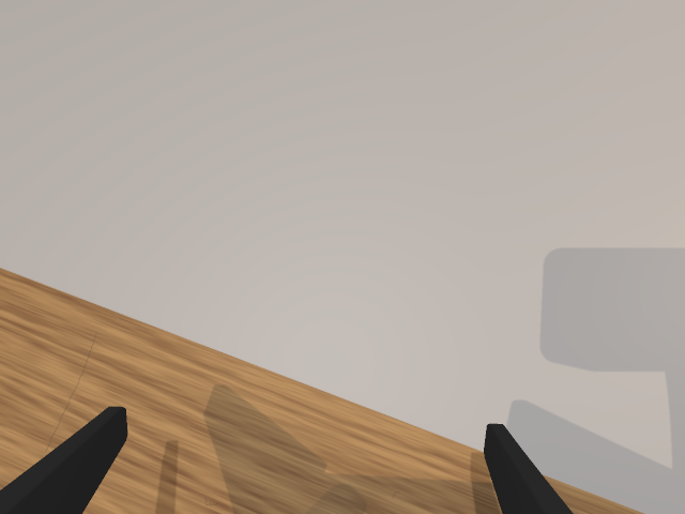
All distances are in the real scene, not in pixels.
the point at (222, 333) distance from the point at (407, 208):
9 centimetres.
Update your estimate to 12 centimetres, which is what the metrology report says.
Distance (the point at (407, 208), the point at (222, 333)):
12 centimetres.
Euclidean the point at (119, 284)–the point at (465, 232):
19 centimetres.
